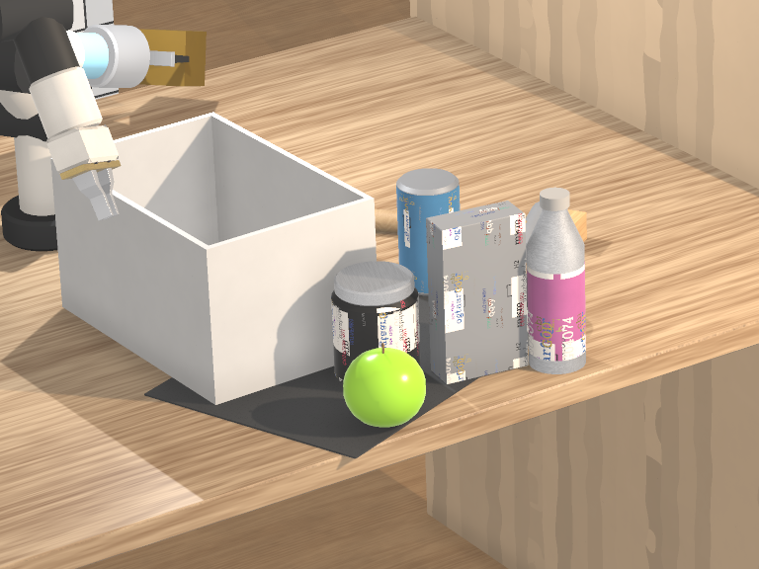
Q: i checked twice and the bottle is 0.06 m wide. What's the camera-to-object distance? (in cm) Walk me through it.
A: Real size ≈ 6.0 cm (your figure)
Edge pixels: (527, 281), (584, 280)
Size in pixels = √((584 - 527)² + (281 - 280)²) = 57 px
Focal length ≈ 3780 px
Depth = focal length · real size / size in pixels = 3780 · 6.0 / 57 = 397.9 cm
